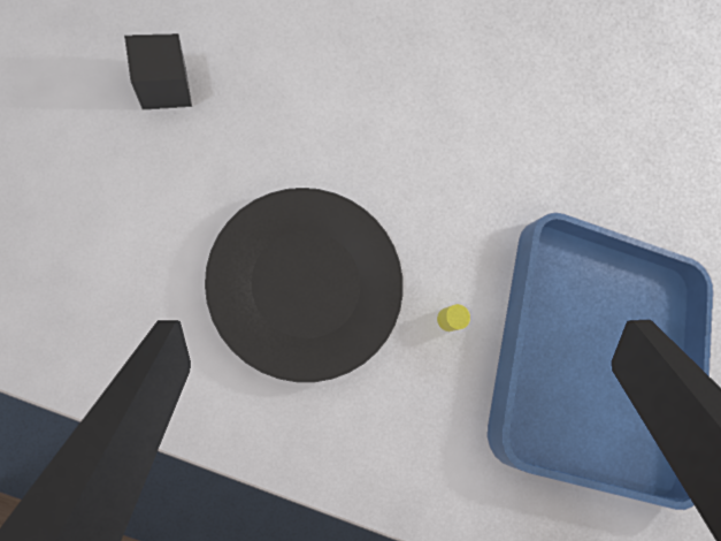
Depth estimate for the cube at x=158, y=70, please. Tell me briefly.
Around 38.1 cm.
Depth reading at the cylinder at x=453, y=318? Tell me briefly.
Depth: 41.2 cm.
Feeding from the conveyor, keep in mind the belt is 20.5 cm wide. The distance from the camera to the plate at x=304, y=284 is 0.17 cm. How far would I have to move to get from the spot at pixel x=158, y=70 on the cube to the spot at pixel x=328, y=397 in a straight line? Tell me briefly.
Roughly 30.2 cm.
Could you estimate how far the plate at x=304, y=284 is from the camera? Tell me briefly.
Roughly 40.8 cm. The 0.17 cm figure must have the wrong number or unit.
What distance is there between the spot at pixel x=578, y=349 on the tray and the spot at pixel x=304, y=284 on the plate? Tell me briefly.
I'd say 27.3 cm.
